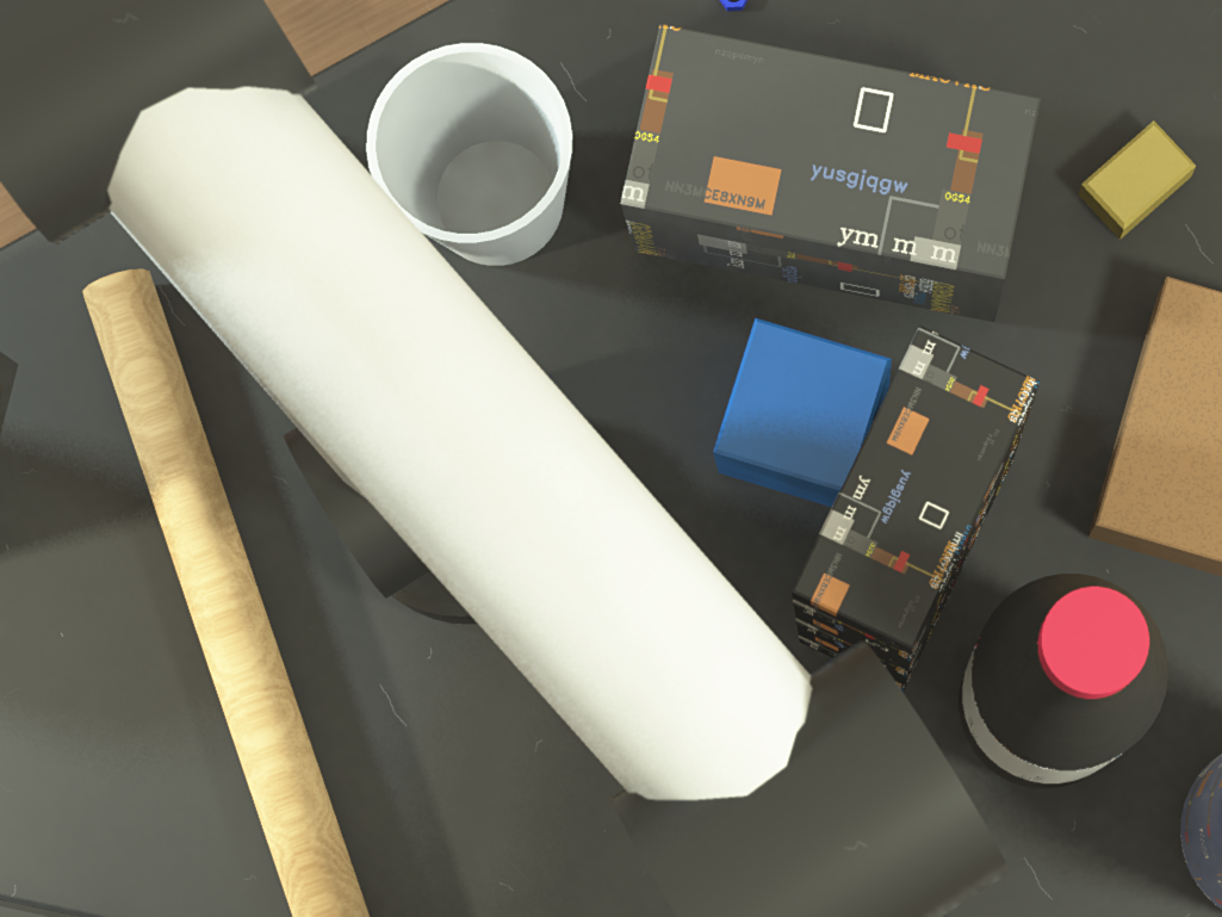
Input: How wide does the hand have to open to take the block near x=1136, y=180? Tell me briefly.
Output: The block near x=1136, y=180 measures 2.4 centimetres across.
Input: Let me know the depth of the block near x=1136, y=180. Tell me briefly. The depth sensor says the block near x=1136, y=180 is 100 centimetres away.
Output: Along the camera's viewing axis, the block near x=1136, y=180 is 100 centimetres out.
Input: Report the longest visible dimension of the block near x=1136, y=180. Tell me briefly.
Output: Along its longest axis, the block near x=1136, y=180 measures 3.5 centimetres.
